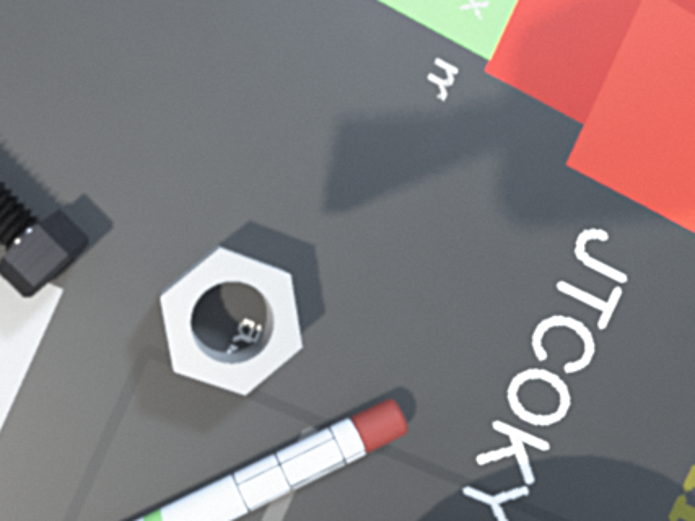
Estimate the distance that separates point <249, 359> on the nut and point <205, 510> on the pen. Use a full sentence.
A straight line from point <249, 359> on the nut to point <205, 510> on the pen would be 4.2 centimeters long.

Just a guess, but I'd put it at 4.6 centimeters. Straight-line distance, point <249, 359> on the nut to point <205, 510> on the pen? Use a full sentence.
From point <249, 359> on the nut to point <205, 510> on the pen it is 4.2 centimeters.

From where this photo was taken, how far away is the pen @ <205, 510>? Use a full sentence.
The depth of the pen @ <205, 510> is 21.5 centimeters.

